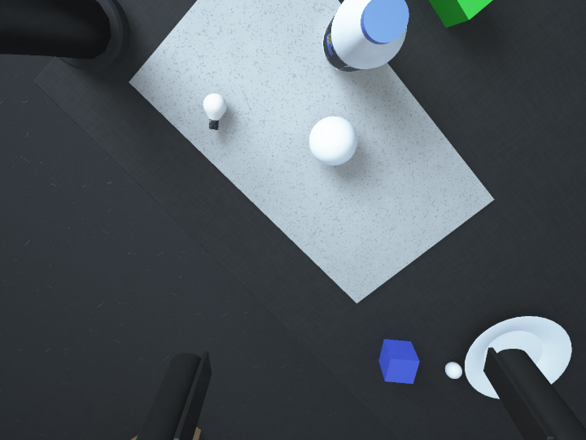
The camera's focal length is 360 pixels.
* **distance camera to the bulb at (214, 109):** 420 mm
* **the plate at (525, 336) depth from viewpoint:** 561 mm
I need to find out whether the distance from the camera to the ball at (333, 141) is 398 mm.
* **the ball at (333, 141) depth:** 402 mm
